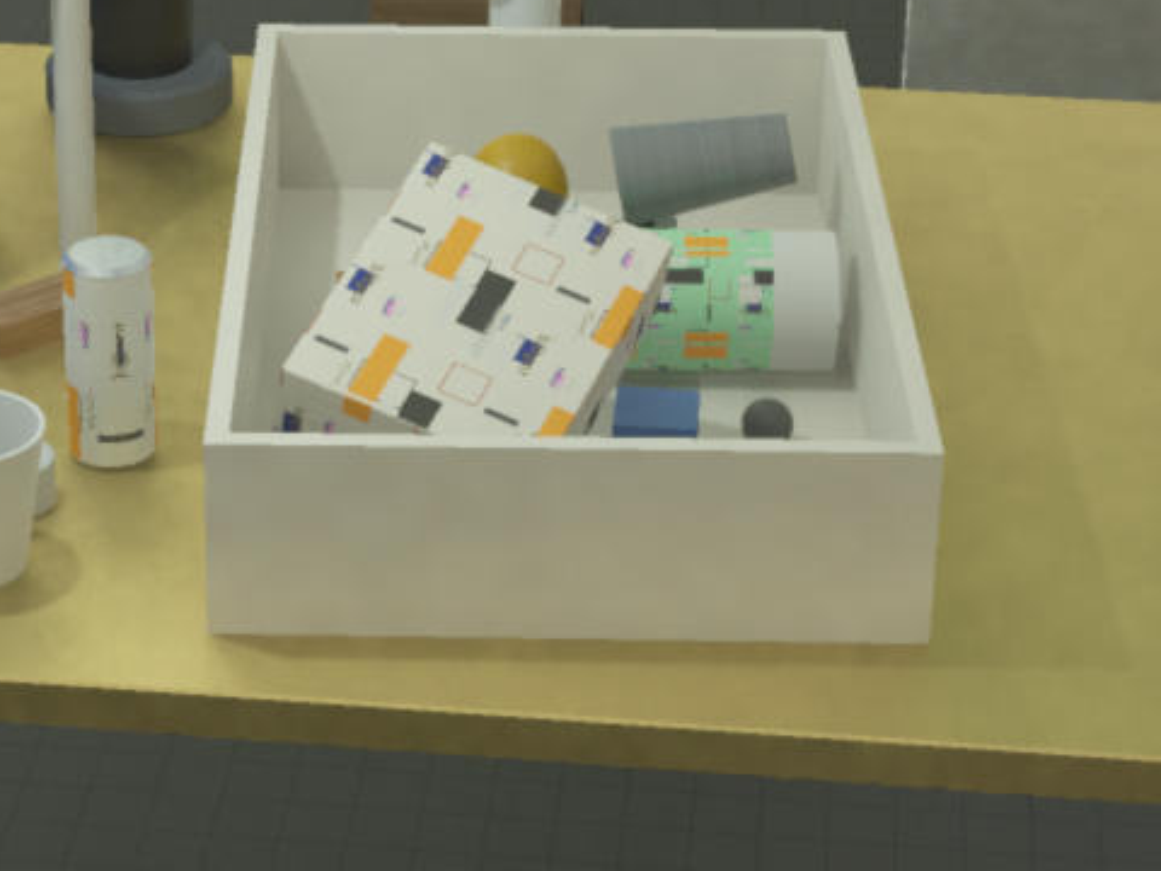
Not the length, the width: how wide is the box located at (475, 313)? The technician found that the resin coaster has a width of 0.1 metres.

About 0.17 metres

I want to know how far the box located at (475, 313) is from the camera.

About 2.14 metres

